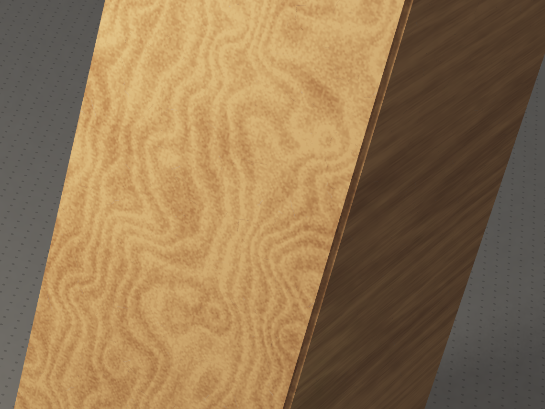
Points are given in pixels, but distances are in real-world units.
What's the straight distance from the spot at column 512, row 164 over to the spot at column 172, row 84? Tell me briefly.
About 1.07 m.
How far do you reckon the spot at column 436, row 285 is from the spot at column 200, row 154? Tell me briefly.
Around 0.27 m.
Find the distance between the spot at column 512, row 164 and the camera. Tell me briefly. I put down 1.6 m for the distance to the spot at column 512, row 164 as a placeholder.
Roughly 2.3 m.
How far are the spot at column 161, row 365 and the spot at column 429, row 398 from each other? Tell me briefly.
0.57 m or so.
